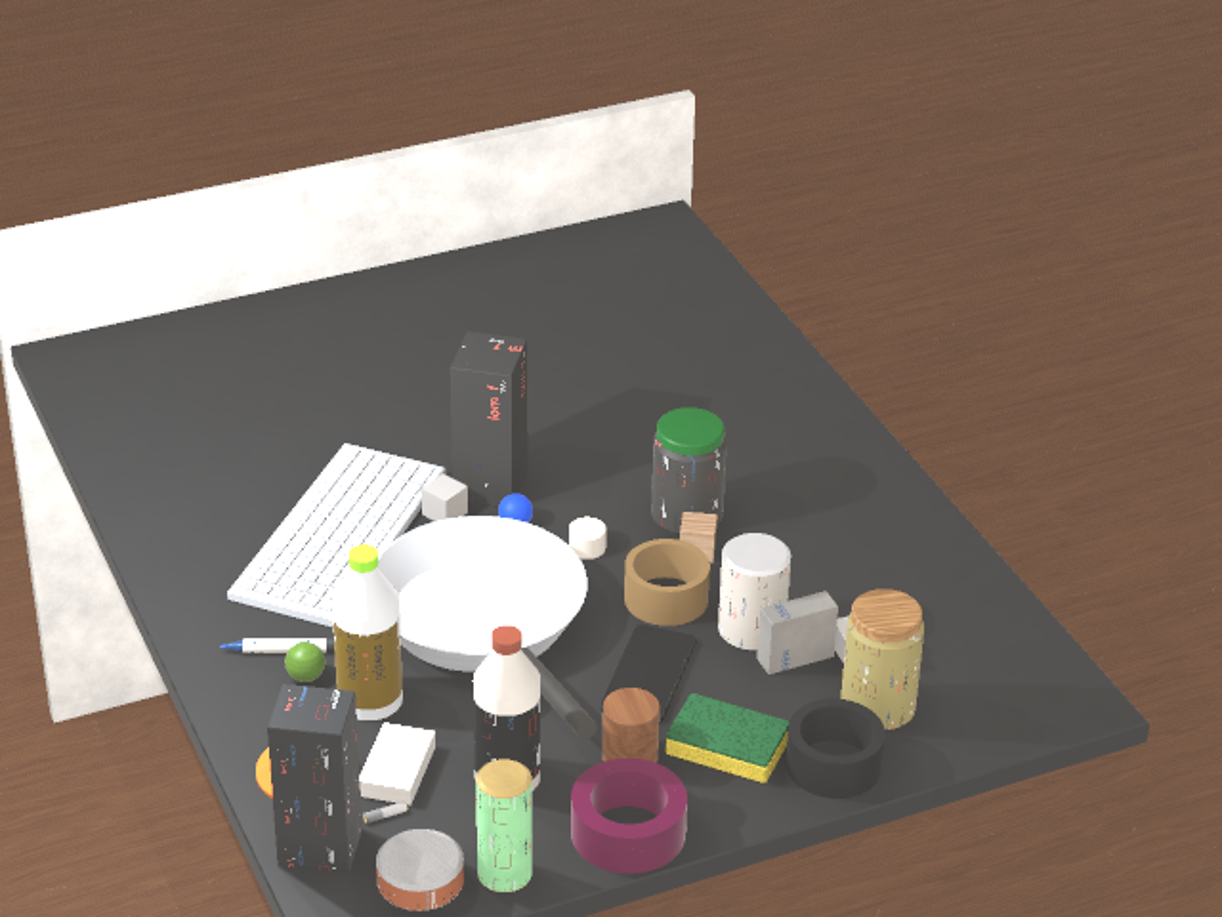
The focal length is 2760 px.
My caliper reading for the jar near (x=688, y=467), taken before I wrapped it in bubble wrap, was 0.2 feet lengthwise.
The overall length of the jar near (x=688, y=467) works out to 0.2 feet.
